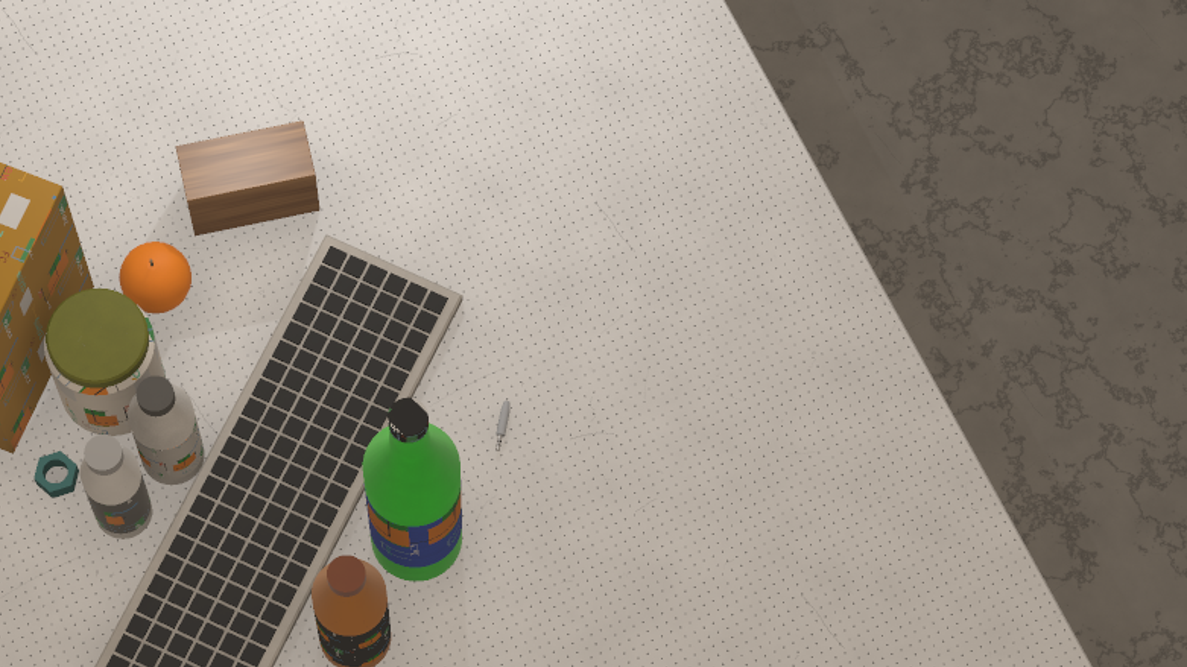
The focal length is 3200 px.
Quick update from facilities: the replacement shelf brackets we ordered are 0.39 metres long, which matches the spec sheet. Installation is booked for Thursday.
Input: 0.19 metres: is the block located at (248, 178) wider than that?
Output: nope
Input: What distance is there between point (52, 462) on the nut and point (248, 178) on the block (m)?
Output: about 0.29 metres
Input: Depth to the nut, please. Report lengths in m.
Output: about 2.66 metres
